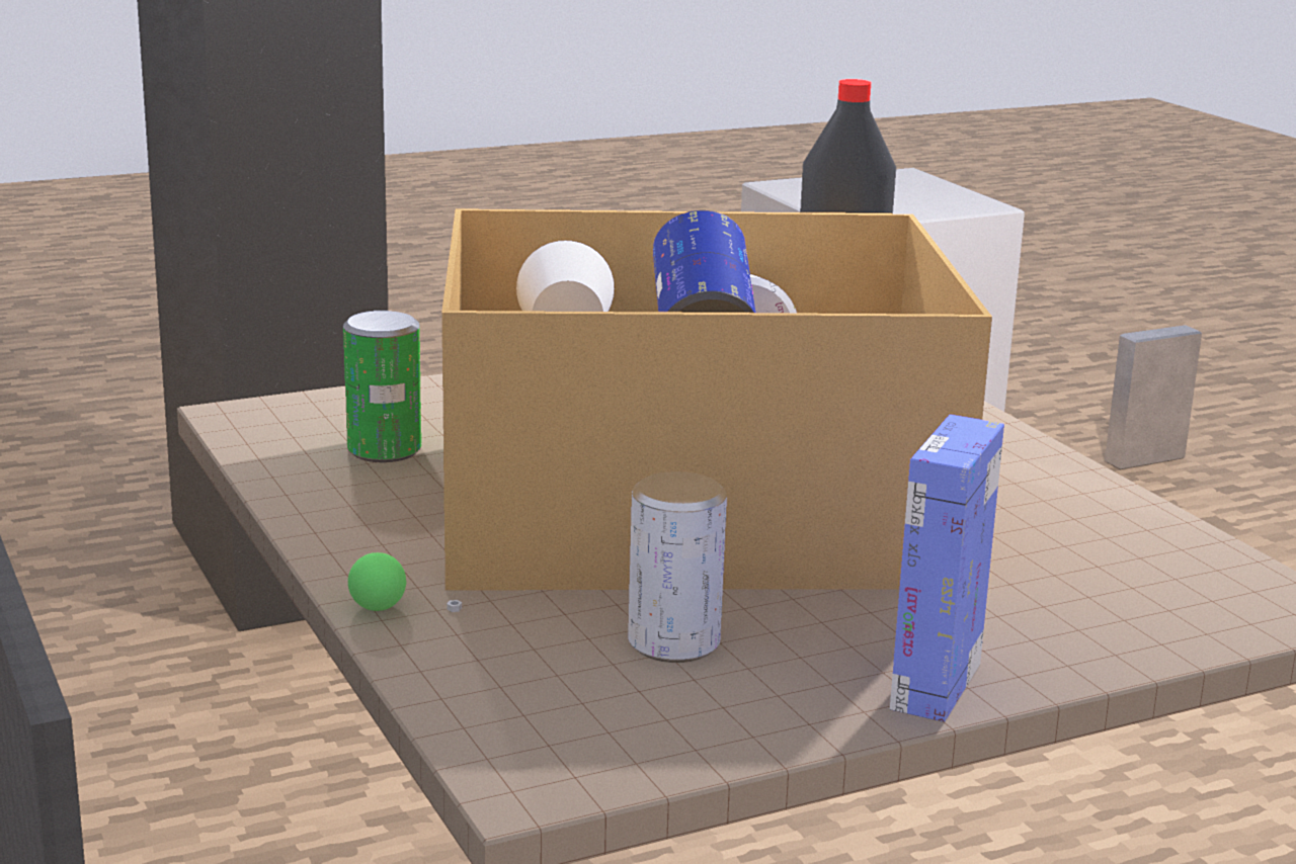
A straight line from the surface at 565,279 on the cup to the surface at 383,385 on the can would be 23cm long.
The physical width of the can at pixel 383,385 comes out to 6cm.
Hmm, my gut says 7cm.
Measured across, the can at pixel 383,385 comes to 6cm.
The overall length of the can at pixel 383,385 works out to 13cm.
